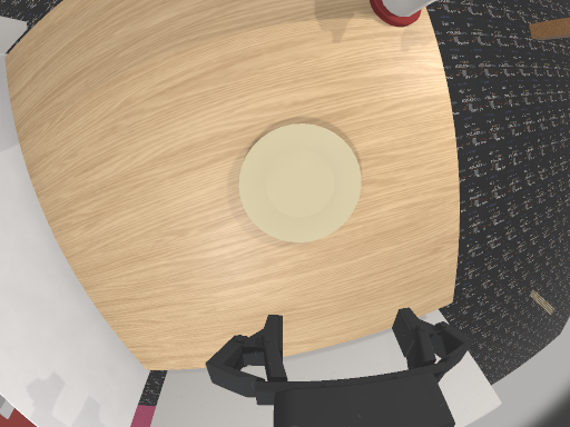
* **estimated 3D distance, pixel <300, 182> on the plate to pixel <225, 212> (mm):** 135
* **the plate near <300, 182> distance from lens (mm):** 413
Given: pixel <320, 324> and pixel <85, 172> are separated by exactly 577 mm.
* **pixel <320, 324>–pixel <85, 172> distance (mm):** 577
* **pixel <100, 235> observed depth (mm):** 434
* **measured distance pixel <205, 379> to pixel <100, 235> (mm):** 532
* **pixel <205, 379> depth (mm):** 656
